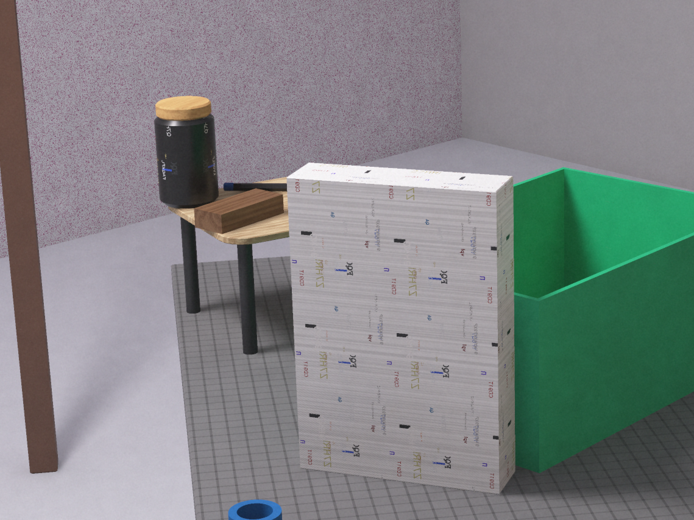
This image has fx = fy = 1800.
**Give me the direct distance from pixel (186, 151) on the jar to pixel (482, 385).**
Approximately 0.57 metres.

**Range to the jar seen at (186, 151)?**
Approximately 2.04 metres.

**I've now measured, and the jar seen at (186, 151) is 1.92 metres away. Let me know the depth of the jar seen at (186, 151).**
1.92 metres.

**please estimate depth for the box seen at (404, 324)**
Approximately 1.53 metres.

